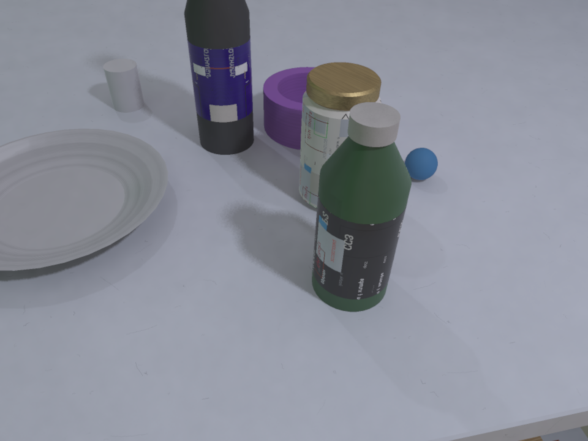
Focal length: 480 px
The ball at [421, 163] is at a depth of 18 inches.
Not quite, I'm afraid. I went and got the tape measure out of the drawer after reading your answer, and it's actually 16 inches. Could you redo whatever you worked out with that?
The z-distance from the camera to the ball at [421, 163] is 16 inches.
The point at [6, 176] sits 16 inches from the camera.
